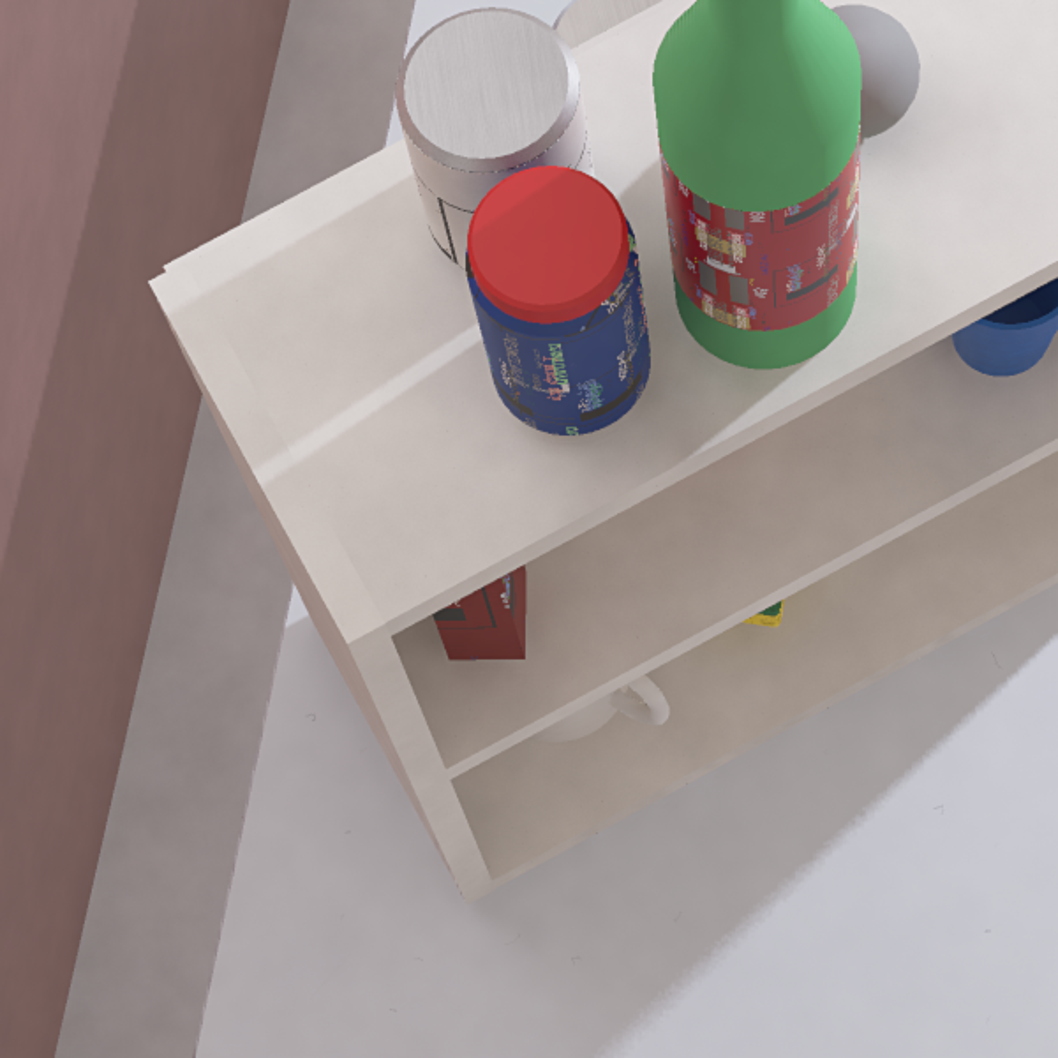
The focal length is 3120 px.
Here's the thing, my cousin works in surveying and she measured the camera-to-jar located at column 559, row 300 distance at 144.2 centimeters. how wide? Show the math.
Depth ≈ 144.2 cm, as given
Edge pixels: (478, 317), (641, 284)
Apparent size = sqrt((641 - 478)^2 + (317 - 284)^2) = 166 px
True size = depth * apparent size / focal length = 144.2 * 166 / 3120 = 7.7 cm
